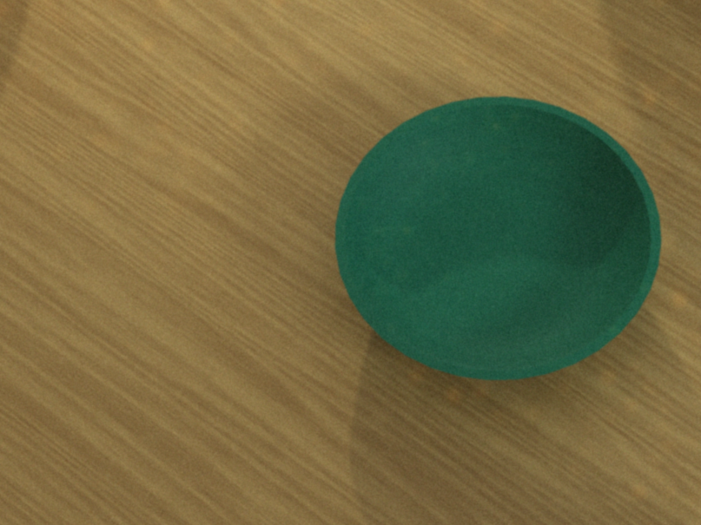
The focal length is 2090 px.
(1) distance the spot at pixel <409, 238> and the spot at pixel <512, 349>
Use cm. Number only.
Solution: 5
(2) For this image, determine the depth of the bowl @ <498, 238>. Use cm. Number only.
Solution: 63
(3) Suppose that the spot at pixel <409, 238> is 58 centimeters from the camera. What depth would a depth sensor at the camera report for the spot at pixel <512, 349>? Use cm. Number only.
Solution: 56
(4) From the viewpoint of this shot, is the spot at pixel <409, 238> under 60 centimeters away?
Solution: Yep.
